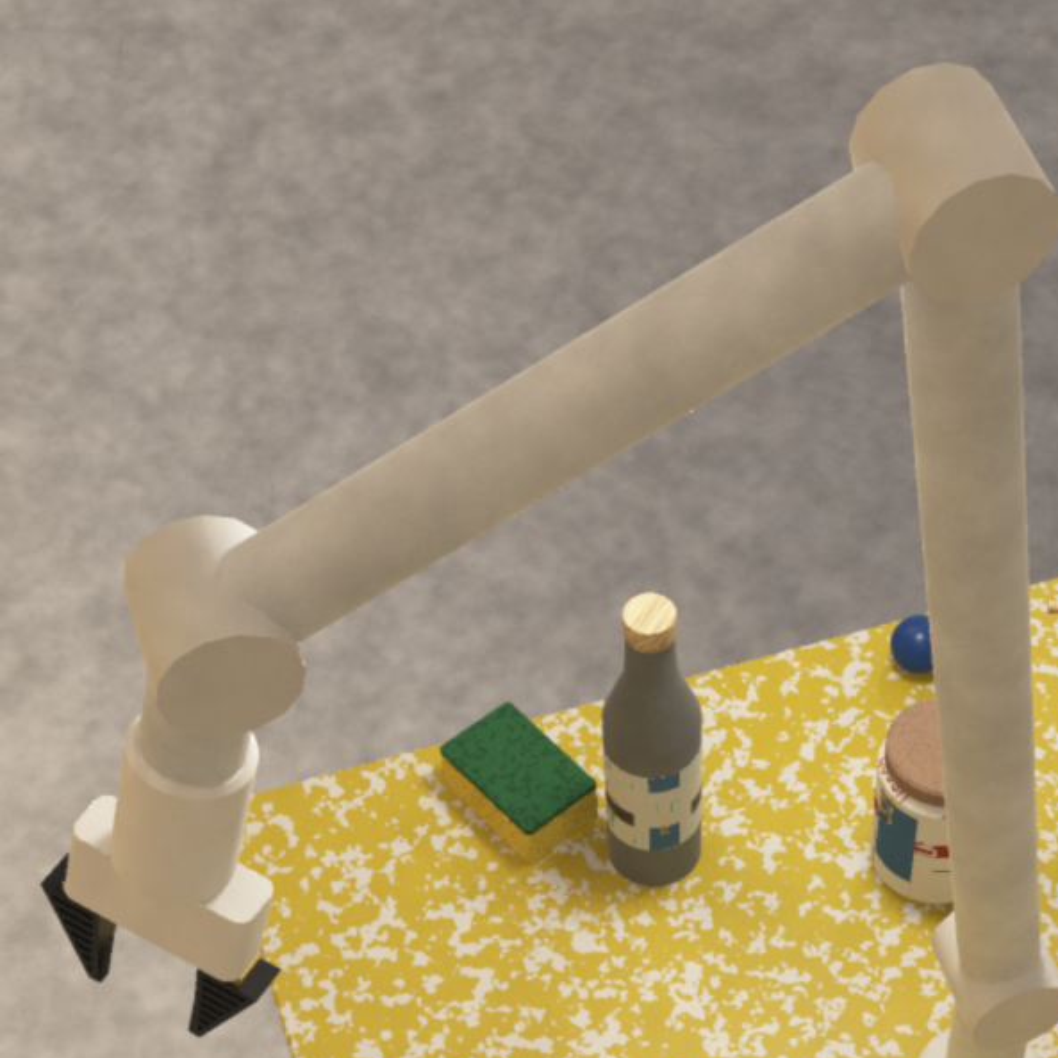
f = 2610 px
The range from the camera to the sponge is 5.4 ft.
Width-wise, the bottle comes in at 0.2 ft.
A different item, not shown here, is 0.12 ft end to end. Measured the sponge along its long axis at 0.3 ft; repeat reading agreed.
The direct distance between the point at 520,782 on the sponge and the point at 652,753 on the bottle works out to 0.4 ft.
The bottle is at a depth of 4.8 ft.
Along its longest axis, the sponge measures 0.3 ft.
